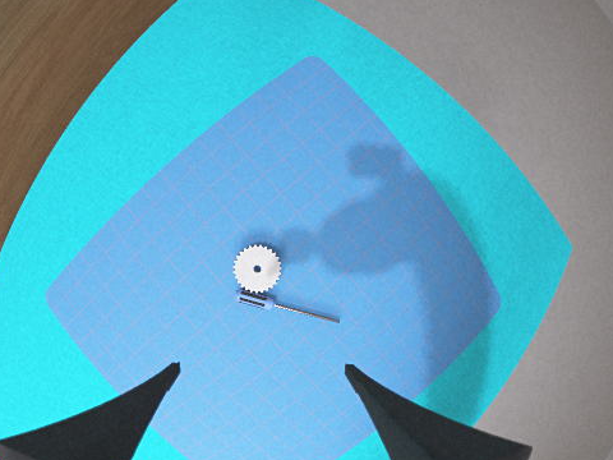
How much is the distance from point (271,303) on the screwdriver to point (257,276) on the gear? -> 3 cm
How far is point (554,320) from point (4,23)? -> 230 cm
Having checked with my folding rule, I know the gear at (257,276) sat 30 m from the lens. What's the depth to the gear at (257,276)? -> I think there's been a mix-up: it looks like 30 cm, not 30 m.
